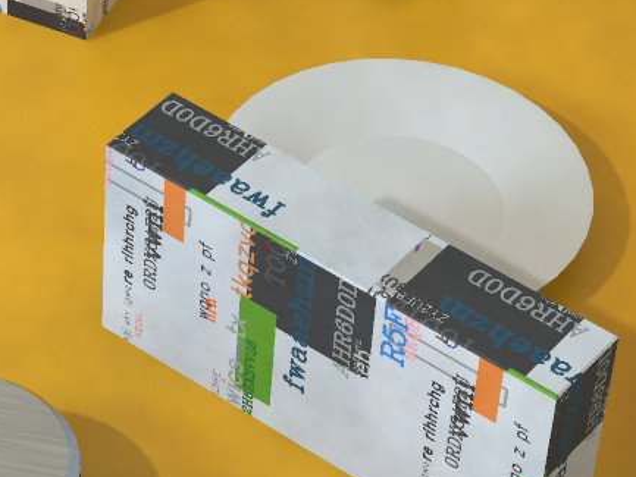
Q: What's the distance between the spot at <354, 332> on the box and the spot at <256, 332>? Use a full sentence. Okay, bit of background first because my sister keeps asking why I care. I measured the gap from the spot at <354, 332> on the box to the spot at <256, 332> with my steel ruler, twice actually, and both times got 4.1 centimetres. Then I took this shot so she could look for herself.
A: Taking depth into account, the spot at <354, 332> on the box and the spot at <256, 332> are 4.1 centimetres apart.
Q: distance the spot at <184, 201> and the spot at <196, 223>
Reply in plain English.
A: Straight-line distance, the spot at <184, 201> to the spot at <196, 223>: 0.8 centimetres.
